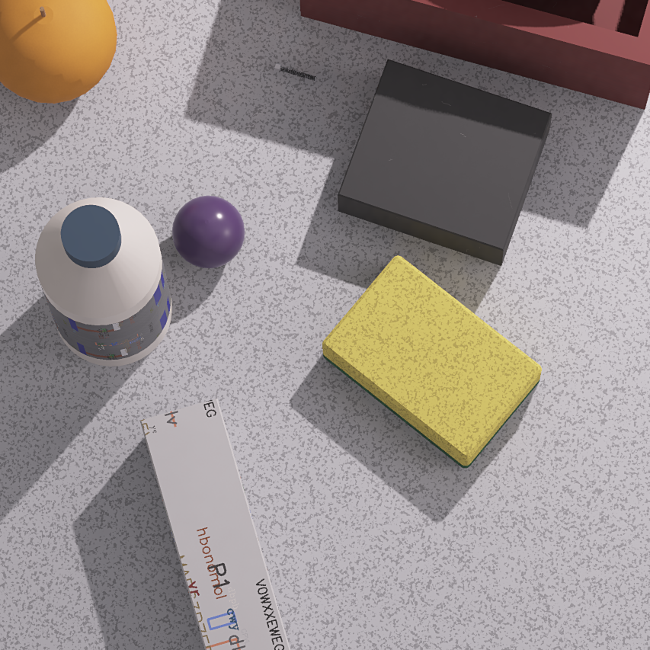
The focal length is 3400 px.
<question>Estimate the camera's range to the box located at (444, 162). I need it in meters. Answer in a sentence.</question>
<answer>The box located at (444, 162) has a depth from the camera of 1.85 m.</answer>
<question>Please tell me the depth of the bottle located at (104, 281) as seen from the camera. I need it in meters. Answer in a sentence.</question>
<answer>The bottle located at (104, 281) sits 1.74 m from the camera.</answer>
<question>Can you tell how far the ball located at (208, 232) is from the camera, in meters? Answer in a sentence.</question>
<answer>The camera sees the ball located at (208, 232) at a depth of 1.84 m.</answer>
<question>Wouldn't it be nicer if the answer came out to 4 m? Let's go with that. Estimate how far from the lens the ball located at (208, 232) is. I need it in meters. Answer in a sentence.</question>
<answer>Measured from the camera, the ball located at (208, 232) is 1.84 m away.</answer>
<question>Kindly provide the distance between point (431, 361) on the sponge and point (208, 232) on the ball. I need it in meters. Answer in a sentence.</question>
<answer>A straight line from point (431, 361) on the sponge to point (208, 232) on the ball would be 0.14 m long.</answer>
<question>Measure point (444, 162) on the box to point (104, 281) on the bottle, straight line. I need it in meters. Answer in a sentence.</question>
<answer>A straight line from point (444, 162) on the box to point (104, 281) on the bottle would be 0.22 m long.</answer>
